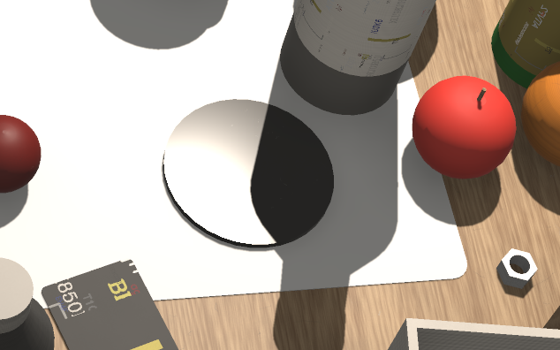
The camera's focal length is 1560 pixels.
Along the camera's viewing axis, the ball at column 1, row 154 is 0.841 metres out.
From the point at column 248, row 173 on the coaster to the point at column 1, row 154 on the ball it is 0.149 metres.
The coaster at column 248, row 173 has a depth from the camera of 0.912 metres.
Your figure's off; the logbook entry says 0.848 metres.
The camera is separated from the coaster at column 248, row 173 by 0.848 metres.
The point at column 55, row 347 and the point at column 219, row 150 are 0.148 metres apart.
